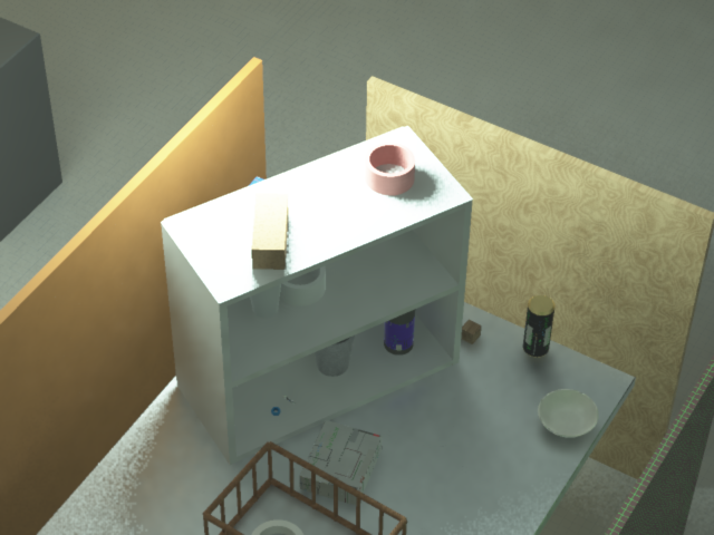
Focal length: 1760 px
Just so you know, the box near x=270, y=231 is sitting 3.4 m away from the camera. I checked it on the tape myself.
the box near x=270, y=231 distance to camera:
3.4 m
